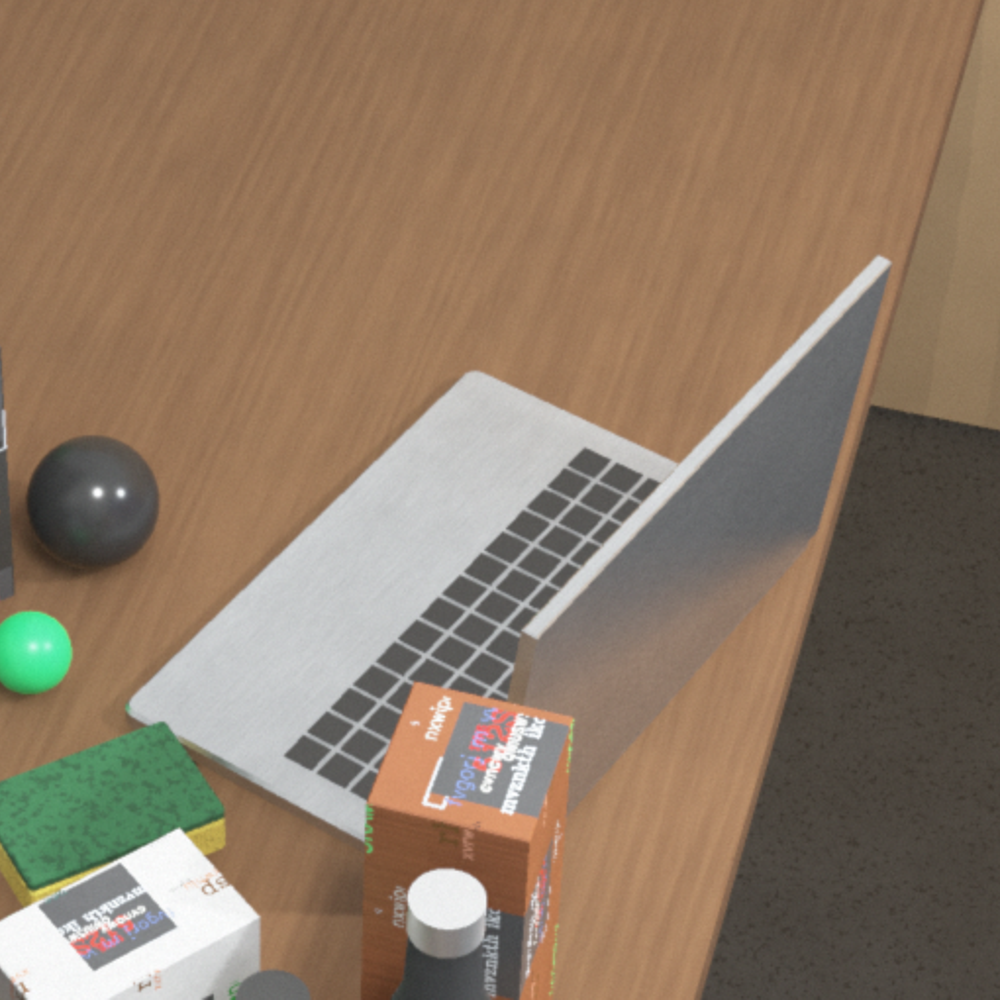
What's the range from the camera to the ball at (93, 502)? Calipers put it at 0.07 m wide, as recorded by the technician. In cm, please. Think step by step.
Physical size = 7.0 cm (from the question)
Opposite edges: (46, 549), (140, 455)
Size in the image = √((140 − 46)² + (549 − 455)²) = 133 px
Focal length ≈ 3990 px
Distance = focal length × physical size / size in the image = 3990 × 7.0 / 133 = 210.0 cm
